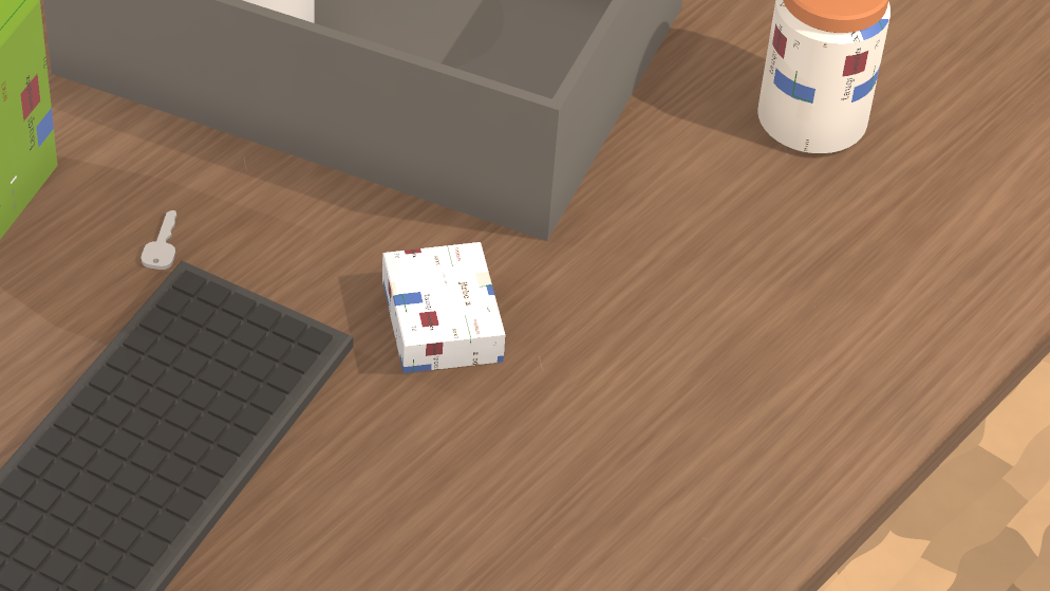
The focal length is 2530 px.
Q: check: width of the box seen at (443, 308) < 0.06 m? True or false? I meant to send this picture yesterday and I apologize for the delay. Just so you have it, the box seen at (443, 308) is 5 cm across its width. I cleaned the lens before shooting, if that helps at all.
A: True.
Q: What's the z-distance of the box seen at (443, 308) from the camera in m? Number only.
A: 1.19
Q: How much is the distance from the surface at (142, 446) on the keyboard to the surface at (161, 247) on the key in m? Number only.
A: 0.13
